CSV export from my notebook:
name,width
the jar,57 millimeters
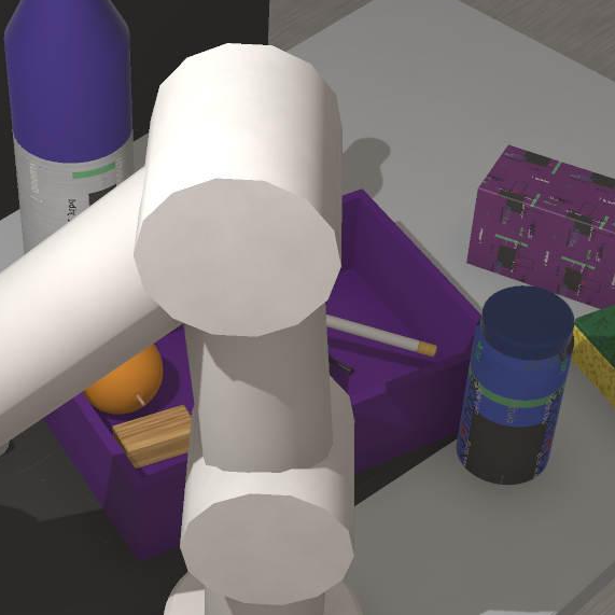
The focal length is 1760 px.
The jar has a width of 57 millimeters.
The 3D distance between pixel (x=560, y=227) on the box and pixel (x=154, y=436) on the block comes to 315 millimeters.
